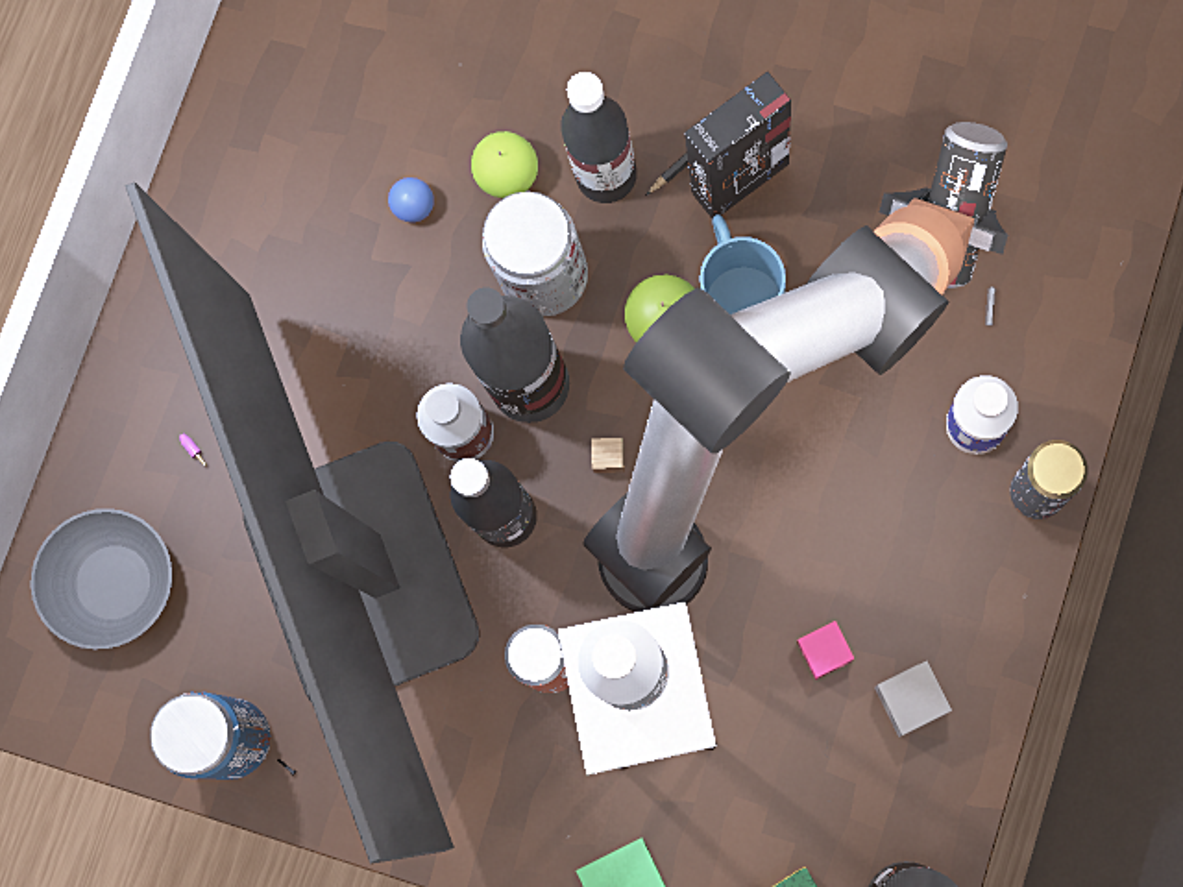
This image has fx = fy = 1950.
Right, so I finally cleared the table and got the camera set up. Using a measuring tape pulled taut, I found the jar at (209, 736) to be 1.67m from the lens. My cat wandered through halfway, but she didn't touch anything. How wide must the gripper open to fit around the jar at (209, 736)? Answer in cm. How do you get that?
Distance from the camera ≈ 167.0 cm (your figure)
Opposite edges: (209, 693), (209, 778)
Apparent size = 778 - 693 = 85 px
Real size = distance from the camera · apparent size / focal length = 167.0 · 85 / 1950 = 7.3 cm
